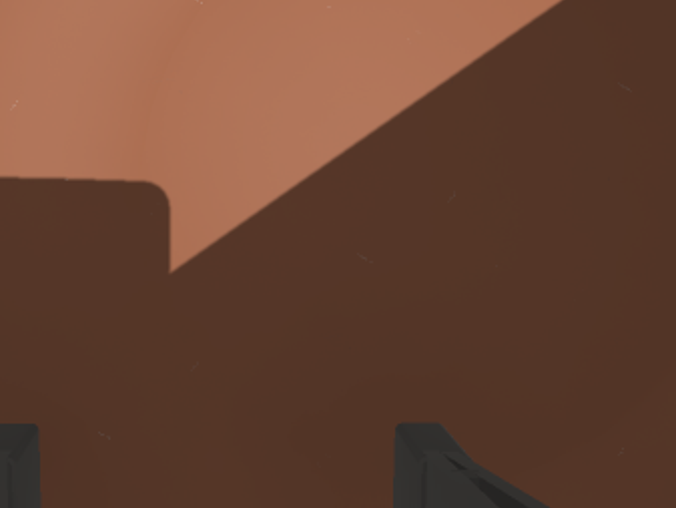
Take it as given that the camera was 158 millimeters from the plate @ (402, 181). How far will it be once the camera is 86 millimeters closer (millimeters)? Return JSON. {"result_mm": 72}
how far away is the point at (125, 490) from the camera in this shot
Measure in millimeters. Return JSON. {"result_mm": 145}
